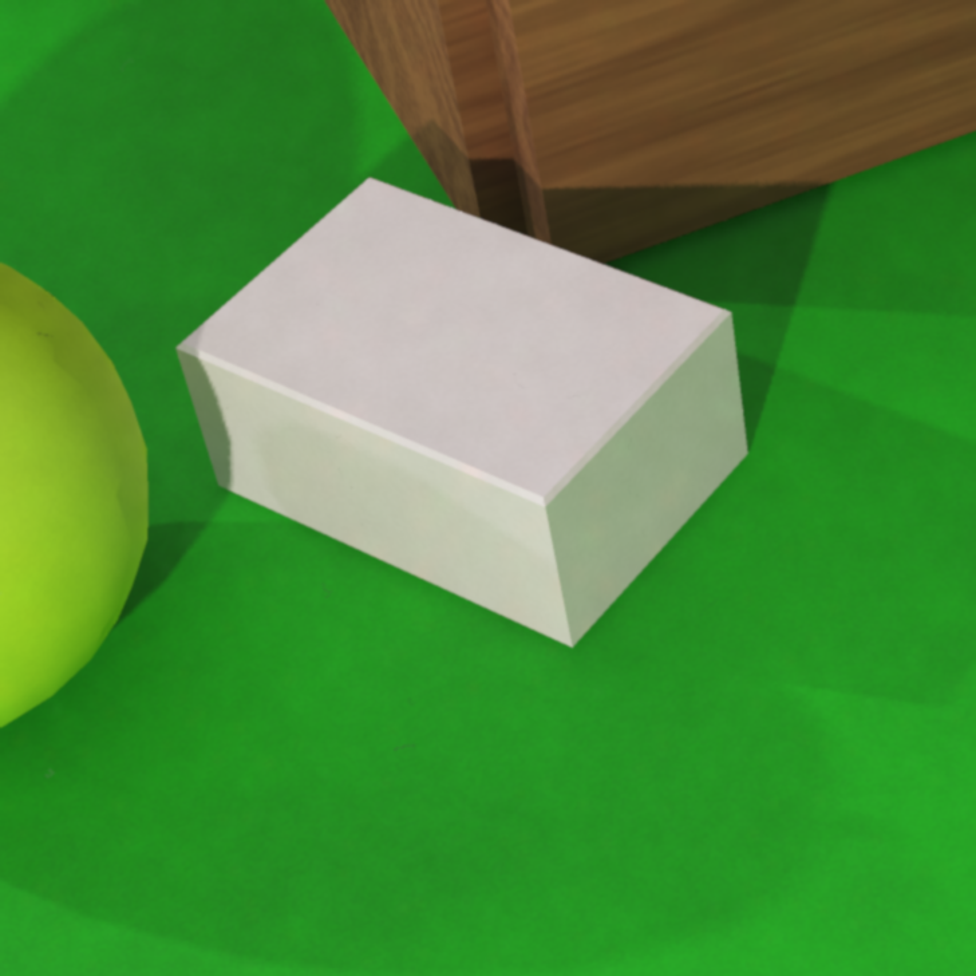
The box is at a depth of 389 mm.
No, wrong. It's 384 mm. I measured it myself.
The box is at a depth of 384 mm.
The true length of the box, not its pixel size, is 77 mm.
